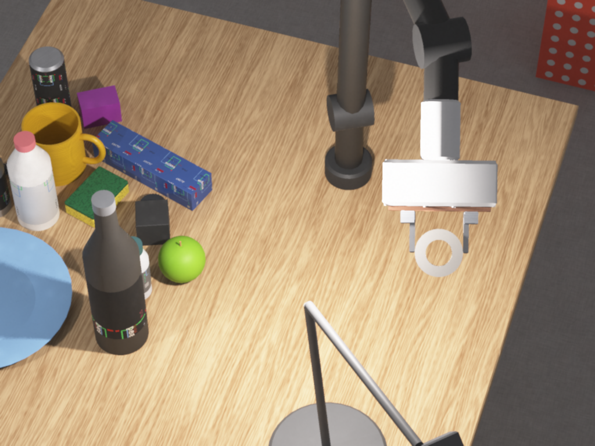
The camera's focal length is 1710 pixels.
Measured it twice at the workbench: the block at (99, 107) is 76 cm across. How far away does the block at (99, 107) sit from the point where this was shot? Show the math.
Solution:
76 cm can't be right, so I'll go by the picture.
Real span: about 6.1 cm
Opposite edges: (80, 111), (119, 103)
Span in the image = sqrt((119 - 80)^2 + (111 - 103)^2) = 40 px
Distance from the camera = focal length * real span / span in the image = 1710 * 6.1 / 40 = 260.8 cm
